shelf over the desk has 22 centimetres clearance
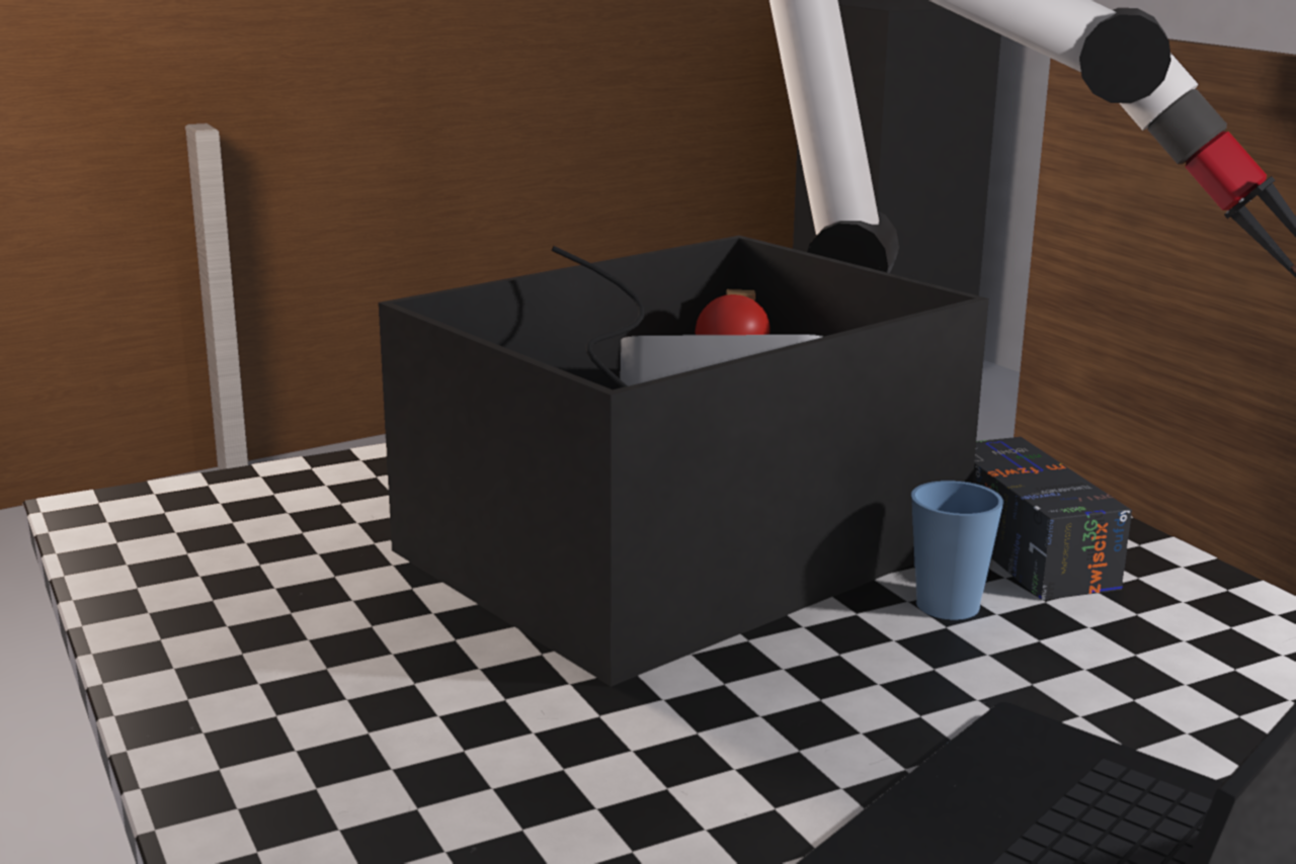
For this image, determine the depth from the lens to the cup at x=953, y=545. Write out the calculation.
Actual size ≈ 10.9 cm
Edge pixels: (957, 482), (957, 618)
Apparent size = 618 - 482 = 136 px
Focal length ≈ 1520 px
Distance = focal length × actual size / apparent size = 1520 × 10.9 / 136 = 121.8 cm
